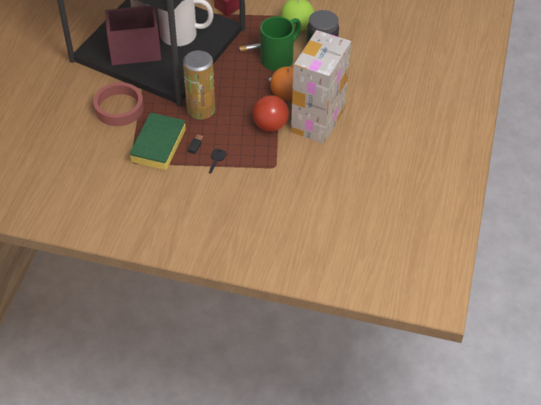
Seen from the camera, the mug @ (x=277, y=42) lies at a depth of 1.87 meters.
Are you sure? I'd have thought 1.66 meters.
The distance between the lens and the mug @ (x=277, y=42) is 1.87 meters.
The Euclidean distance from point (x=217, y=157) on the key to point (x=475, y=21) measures 0.65 meters.
